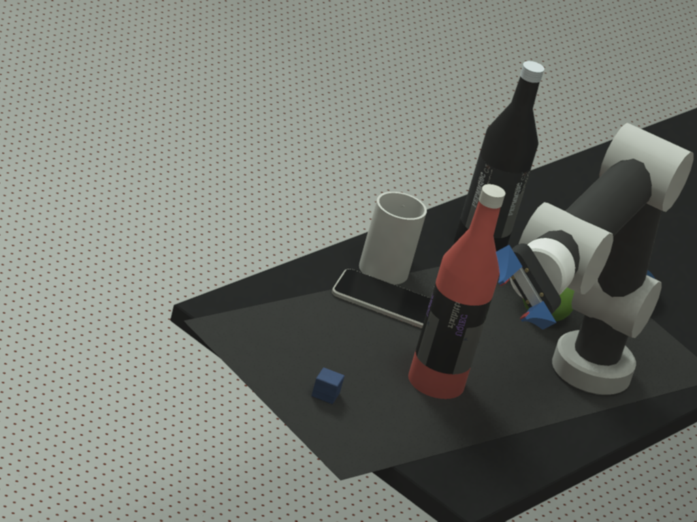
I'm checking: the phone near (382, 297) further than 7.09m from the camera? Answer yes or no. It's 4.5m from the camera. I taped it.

No

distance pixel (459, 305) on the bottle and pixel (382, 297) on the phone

~0.31m

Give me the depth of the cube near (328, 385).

~4.21m

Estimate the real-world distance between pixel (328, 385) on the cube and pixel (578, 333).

~0.48m

